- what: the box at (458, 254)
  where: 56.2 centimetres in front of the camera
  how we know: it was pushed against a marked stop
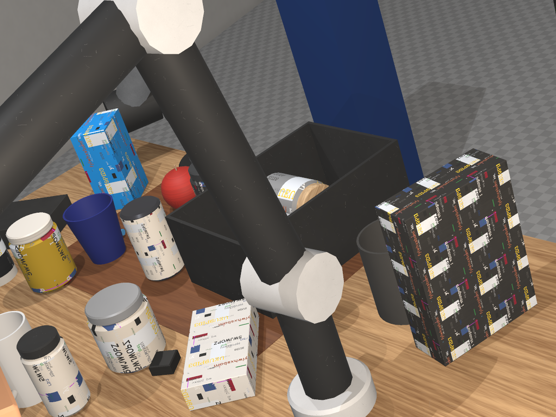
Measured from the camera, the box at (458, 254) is 56.2 centimetres away.
